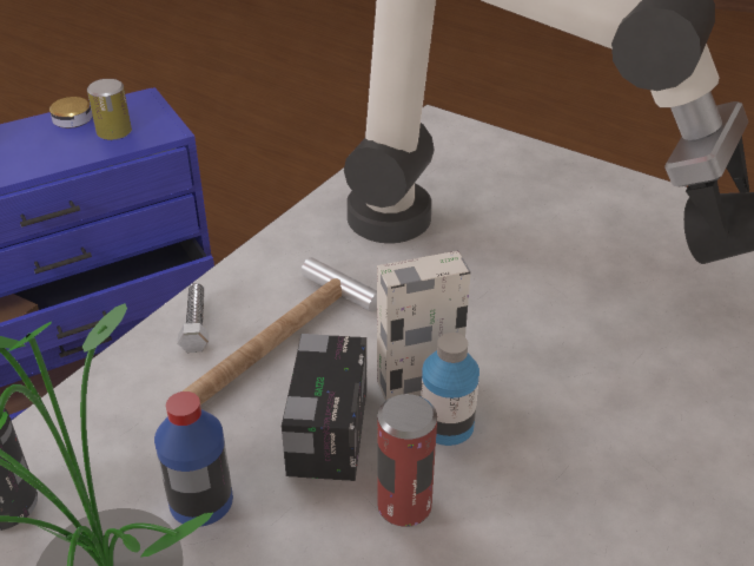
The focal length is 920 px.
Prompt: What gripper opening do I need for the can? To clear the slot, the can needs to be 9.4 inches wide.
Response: Approximately 2 inches

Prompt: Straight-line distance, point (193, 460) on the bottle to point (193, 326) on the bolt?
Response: Approximately 10.4 inches

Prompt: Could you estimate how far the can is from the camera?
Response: Approximately 32.2 inches

